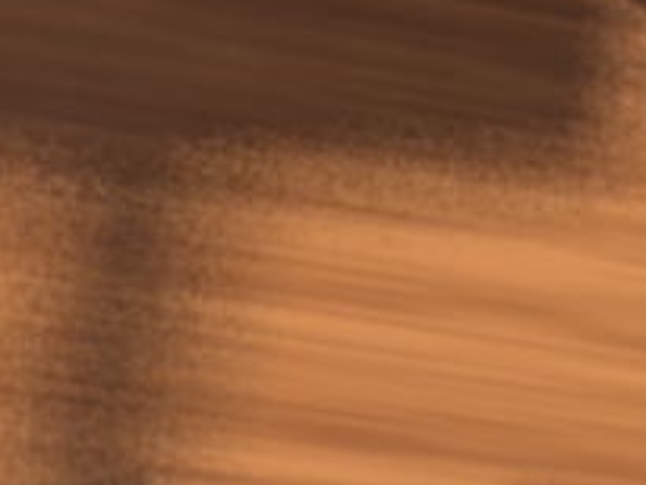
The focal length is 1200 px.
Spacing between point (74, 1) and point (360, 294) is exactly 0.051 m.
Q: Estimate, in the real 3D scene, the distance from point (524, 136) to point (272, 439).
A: 0.059 m
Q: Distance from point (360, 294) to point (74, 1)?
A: 0.051 m
